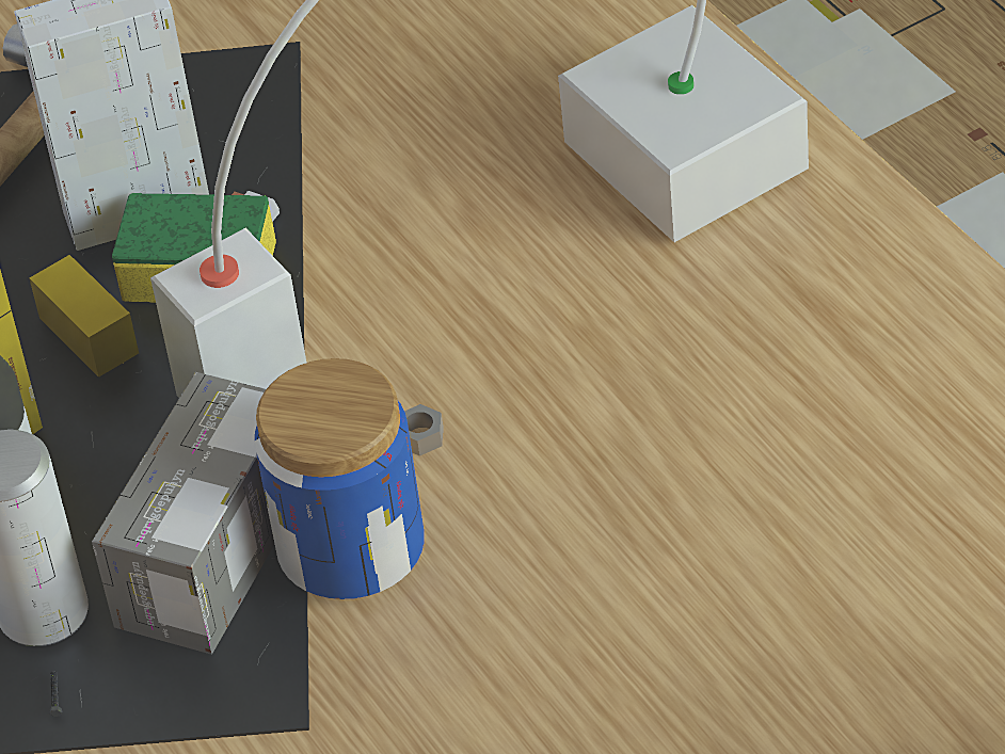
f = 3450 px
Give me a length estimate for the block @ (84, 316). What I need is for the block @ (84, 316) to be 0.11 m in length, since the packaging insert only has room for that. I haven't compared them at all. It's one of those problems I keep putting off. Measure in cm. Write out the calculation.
Distance from the camera ~ 212.0 cm
Edge pixels: (40, 271), (128, 359)
Span in pixels = sqrt((128 - 40)**2 + (359 - 271)**2) = 124 px
Actual span = distance from the camera * span in pixels / focal length = 212.0 * 124 / 3450 = 7.6 cm
